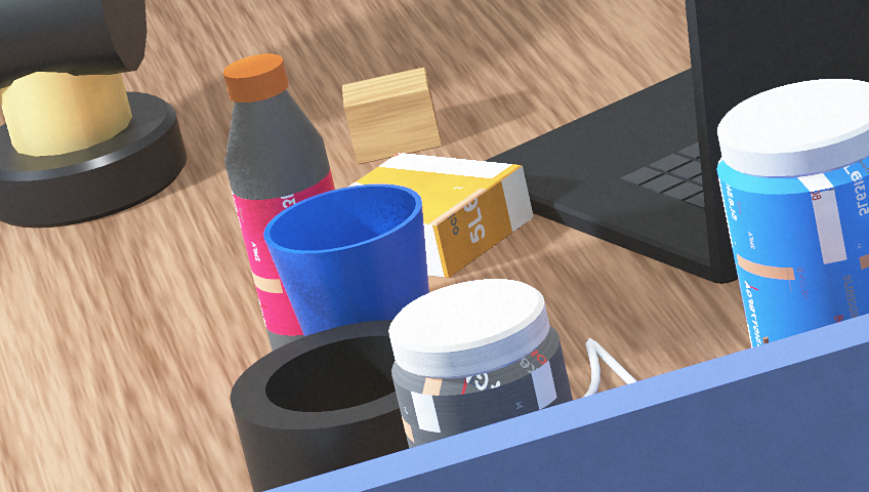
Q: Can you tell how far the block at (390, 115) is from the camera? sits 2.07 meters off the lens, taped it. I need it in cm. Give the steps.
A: Depth = 207.0 cm, as given
No estimate is needed, so the answer is 207.0 cm.
